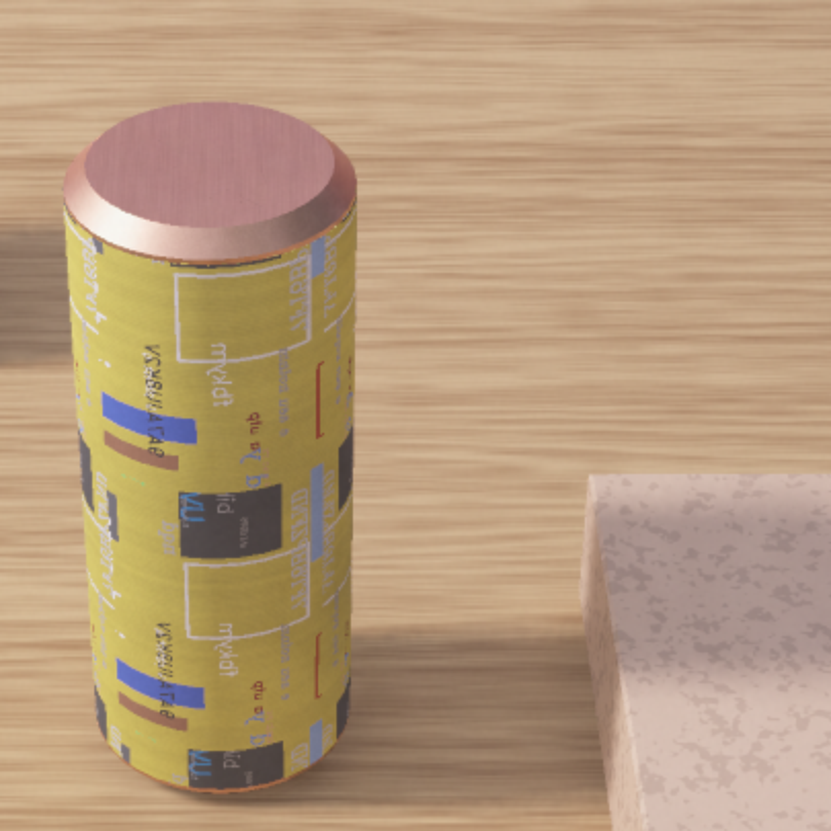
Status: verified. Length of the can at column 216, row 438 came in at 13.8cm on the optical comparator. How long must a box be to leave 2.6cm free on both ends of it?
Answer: Going by the figure you gave, it's 19cm.
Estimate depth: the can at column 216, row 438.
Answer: The distance between the lens and the can at column 216, row 438 is 48cm.
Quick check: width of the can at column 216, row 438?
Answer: The true width of the can at column 216, row 438 is 5.1cm.
